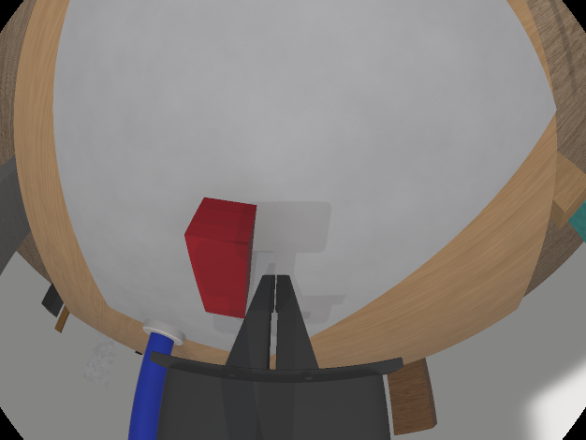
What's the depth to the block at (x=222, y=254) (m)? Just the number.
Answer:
0.123
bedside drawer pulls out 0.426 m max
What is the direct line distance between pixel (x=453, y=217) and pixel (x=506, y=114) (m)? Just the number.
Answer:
0.099
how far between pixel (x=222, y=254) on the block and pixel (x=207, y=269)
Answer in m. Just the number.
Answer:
0.022
